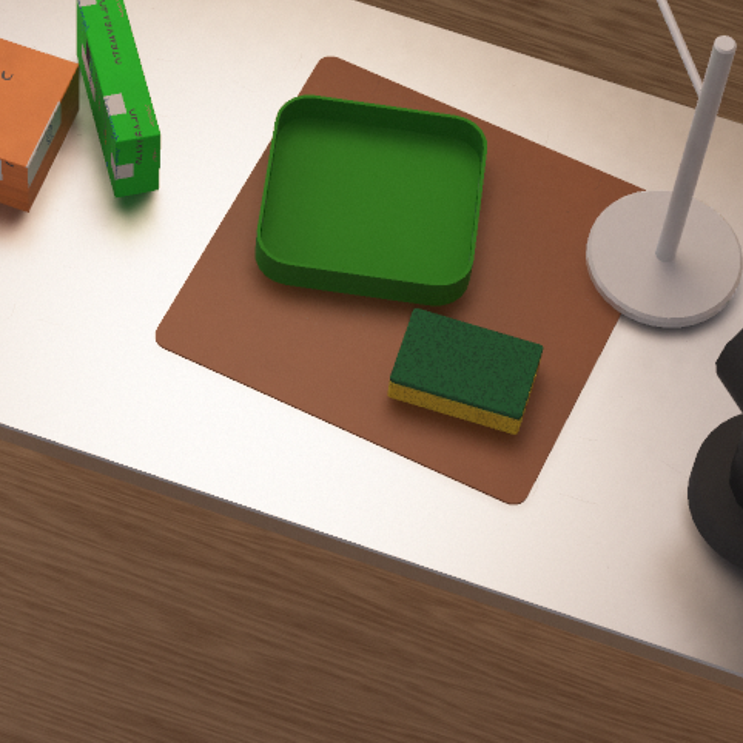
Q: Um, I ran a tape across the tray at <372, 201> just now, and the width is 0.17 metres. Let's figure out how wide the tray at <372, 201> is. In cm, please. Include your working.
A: Real size ≈ 17.0 cm (as stated)
No estimate is needed, so the answer is 17.0 cm.
